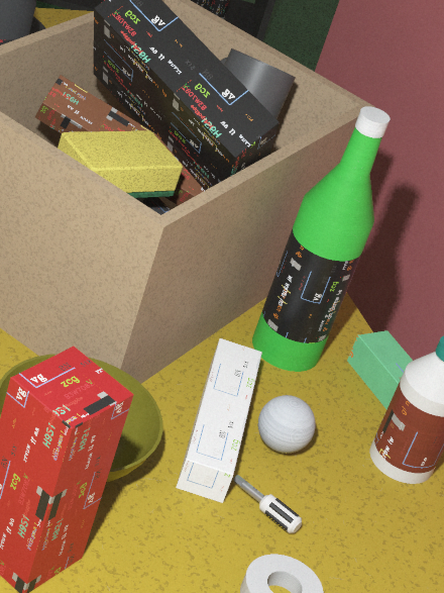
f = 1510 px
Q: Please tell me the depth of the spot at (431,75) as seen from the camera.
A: It's about 2.097 metres away.
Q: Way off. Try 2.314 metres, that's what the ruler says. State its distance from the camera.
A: Depth: 2.314 metres.
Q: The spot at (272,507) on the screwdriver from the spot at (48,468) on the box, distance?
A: It comes to 0.325 metres.
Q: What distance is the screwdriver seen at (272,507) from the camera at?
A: That's 1.56 metres.
